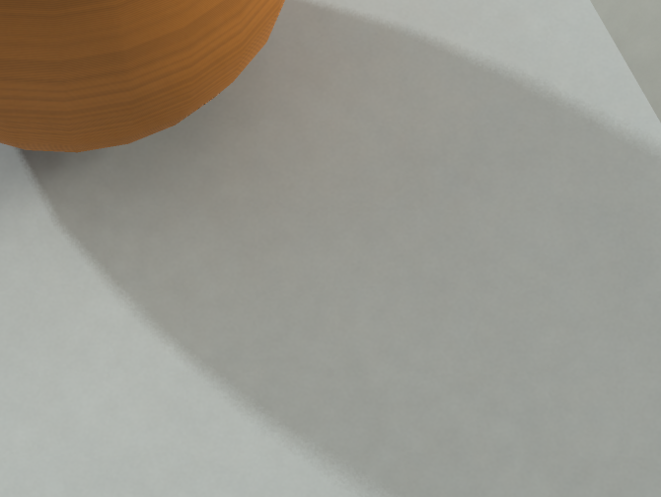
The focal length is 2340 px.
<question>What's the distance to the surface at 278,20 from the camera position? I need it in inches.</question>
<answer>Approximately 17 in.</answer>
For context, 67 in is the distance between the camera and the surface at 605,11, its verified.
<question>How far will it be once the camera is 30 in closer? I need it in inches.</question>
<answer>That comes to 37 in.</answer>
